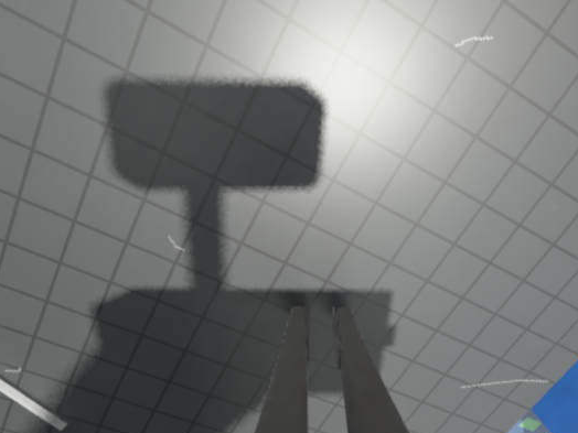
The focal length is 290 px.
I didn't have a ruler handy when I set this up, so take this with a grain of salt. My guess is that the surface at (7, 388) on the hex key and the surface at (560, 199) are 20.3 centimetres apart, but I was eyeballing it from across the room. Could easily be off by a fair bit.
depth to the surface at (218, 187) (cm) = 11.5
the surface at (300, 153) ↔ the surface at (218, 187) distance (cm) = 3.4
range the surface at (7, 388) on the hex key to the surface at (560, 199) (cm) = 25.8
